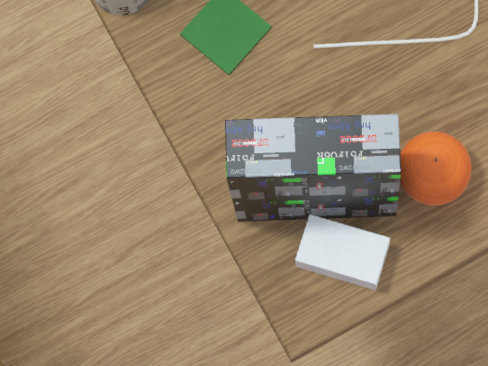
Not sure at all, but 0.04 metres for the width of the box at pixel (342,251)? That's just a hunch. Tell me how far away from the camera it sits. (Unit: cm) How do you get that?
Real span ≈ 5.4 cm
Edge pixels: (334, 278), (350, 226)
Span in pixels = √((350 − 334)² + (278 − 226)²) = 54 px
Focal length ≈ 2090 px
Distance = focal length × real span / span in pixels = 2090 × 5.4 / 54 = 209.0 cm
